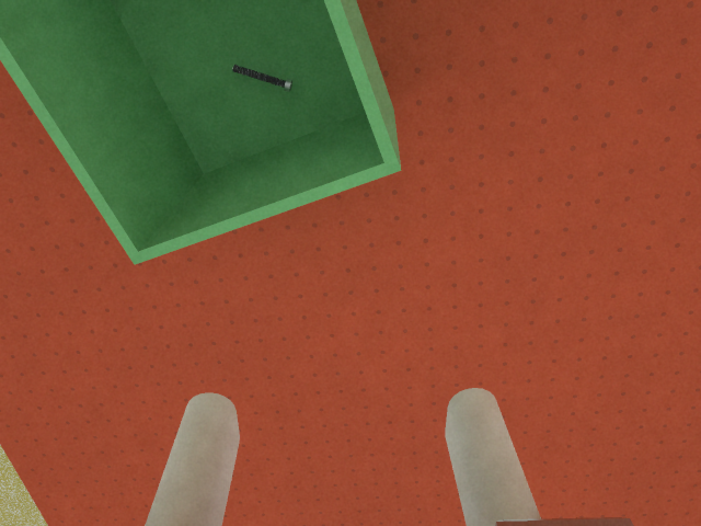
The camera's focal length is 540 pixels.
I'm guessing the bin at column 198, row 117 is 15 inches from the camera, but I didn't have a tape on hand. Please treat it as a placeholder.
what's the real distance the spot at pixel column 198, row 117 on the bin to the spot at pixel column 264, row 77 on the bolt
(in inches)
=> approx. 1.3 inches
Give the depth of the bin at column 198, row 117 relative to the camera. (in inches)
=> approx. 8.3 inches
